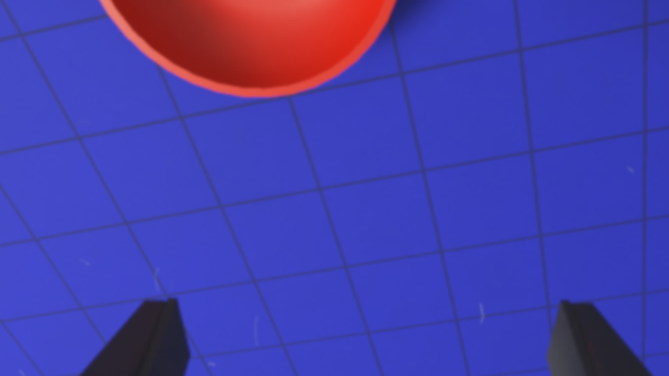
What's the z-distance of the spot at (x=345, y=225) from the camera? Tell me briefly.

I'd say 0.26 metres.

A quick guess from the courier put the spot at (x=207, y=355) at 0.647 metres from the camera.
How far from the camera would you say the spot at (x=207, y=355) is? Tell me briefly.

Roughly 0.313 metres from the viewpoint.

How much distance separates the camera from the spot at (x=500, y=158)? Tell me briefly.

About 0.236 metres.

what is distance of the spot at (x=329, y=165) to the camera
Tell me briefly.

0.244 metres.

